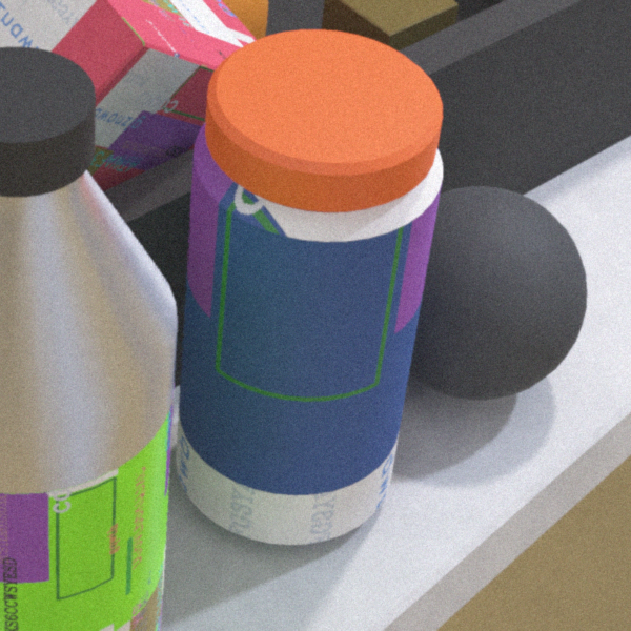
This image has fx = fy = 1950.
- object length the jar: 14.1 cm
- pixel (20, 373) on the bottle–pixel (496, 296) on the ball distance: 19.7 cm
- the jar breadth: 5.9 cm
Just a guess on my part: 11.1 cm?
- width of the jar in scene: 5.9 cm
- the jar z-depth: 46.6 cm
